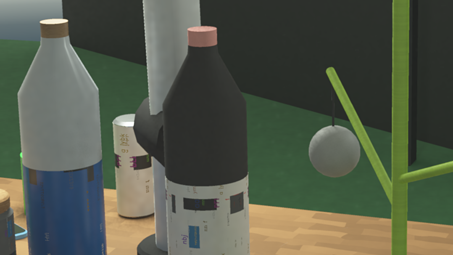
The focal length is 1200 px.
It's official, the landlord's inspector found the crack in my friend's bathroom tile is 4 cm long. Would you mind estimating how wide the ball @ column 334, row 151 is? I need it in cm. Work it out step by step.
Distance ≈ 111.1 cm
Opposite edges: (309, 151), (359, 151)
Apparent span = 359 − 309 = 50 px
Physical span = distance × apparent span ÷ focal length = 111.1 × 50 ÷ 1200 = 4.6 cm
